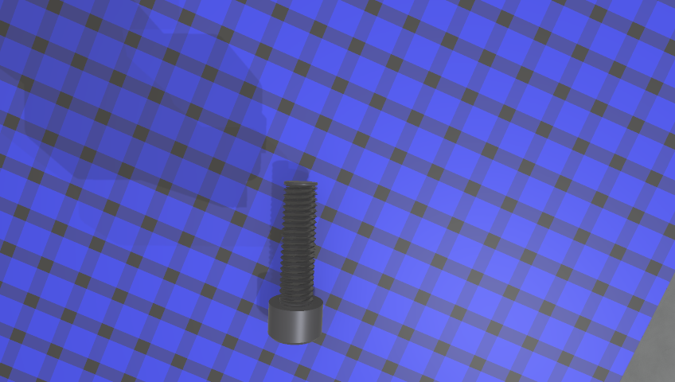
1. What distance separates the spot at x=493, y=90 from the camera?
Approximately 24.9 centimeters.
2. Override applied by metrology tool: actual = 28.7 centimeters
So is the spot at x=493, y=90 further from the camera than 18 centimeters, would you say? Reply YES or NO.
YES.
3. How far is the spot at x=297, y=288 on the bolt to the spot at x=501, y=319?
I get 14.7 centimeters.
